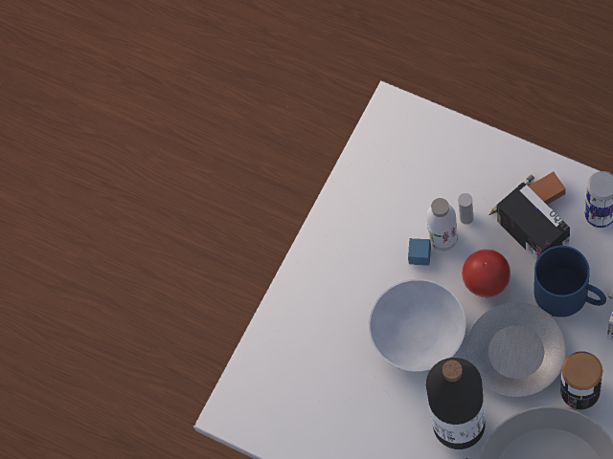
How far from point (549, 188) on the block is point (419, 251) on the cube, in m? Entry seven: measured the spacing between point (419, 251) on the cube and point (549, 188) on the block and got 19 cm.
0.19 meters
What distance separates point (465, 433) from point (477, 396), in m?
0.11 meters
